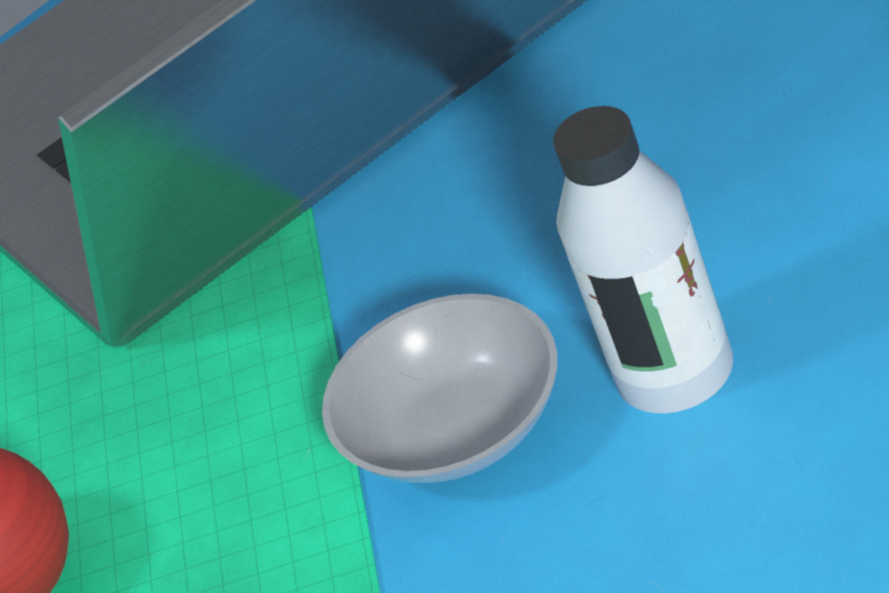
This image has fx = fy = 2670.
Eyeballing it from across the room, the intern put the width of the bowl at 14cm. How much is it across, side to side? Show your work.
Distance ≈ 107.1 cm
Edge pixels: (333, 444), (551, 335)
Span in pixels = √((551 − 333)² + (444 − 335)²) = 244 px
True span = distance × span in pixels ÷ focal length = 107.1 × 244 ÷ 2670 = 9.8 cm
